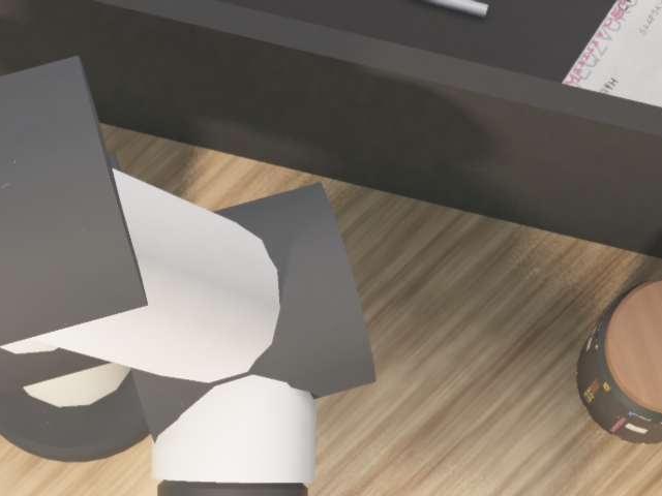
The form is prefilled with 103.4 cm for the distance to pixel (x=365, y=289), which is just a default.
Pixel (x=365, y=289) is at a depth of 118.6 cm.
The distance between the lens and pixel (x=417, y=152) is 110.2 cm.
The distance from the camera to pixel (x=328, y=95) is 104.2 cm.
